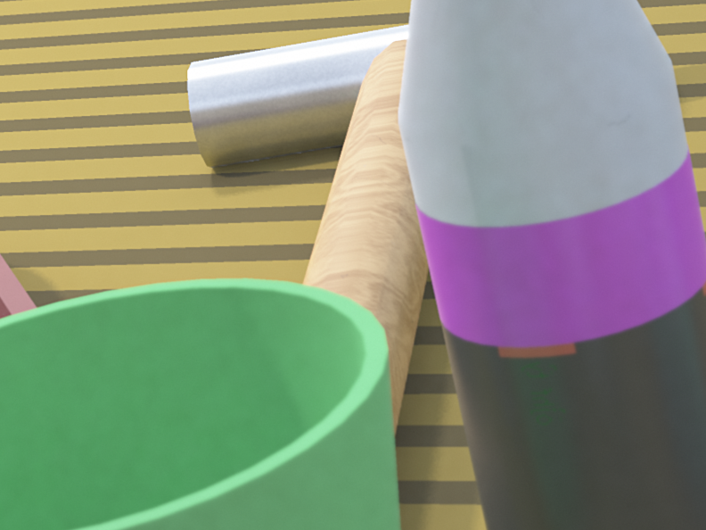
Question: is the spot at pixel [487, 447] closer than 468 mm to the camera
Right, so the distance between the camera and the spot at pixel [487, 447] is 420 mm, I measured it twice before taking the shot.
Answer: yes

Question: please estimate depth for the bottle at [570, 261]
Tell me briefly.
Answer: That's 402 mm.

